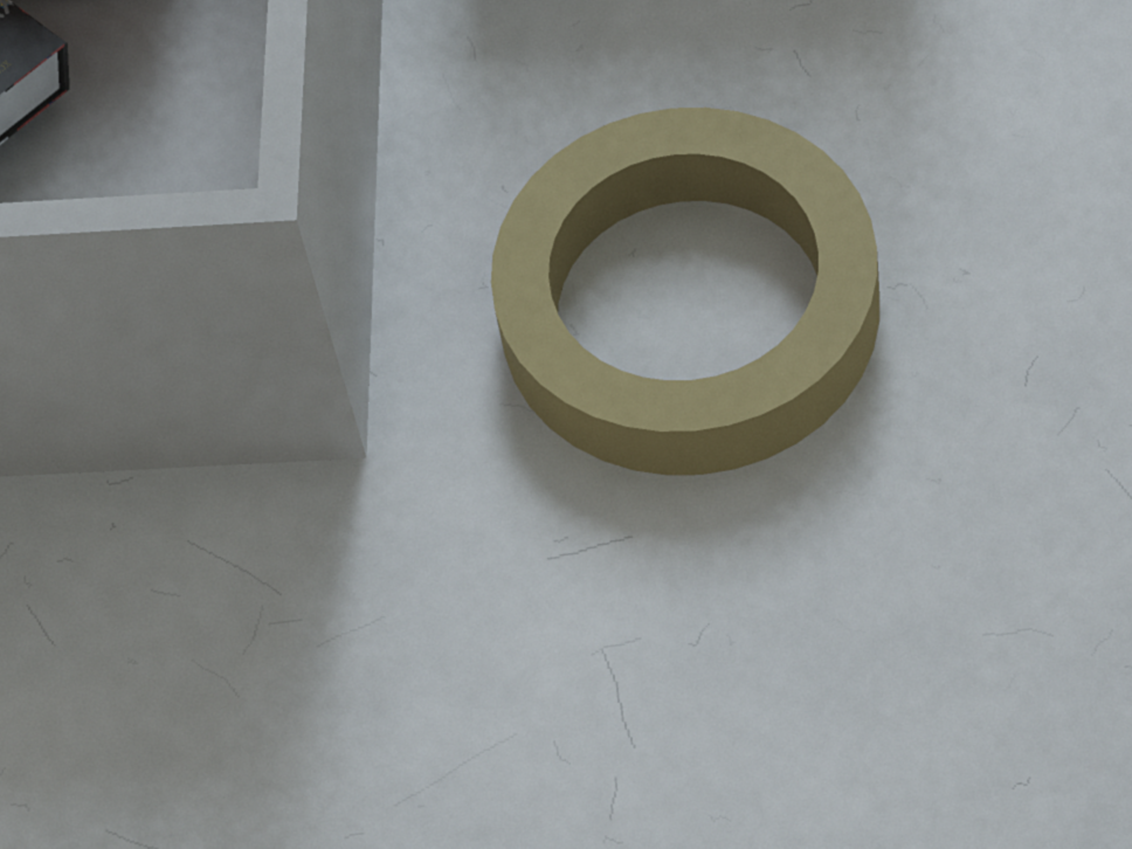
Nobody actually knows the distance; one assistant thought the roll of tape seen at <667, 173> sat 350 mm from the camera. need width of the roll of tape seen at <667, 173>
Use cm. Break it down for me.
Depth ≈ 103.3 cm
Opposite edges: (498, 322), (877, 259)
Apparent size = sqrt((877 - 498)^2 + (322 - 259)^2) = 384 px
Focal length ≈ 3700 px
Physical size = depth * apparent size / focal length = 103.3 * 384 / 3700 = 10.7 cm
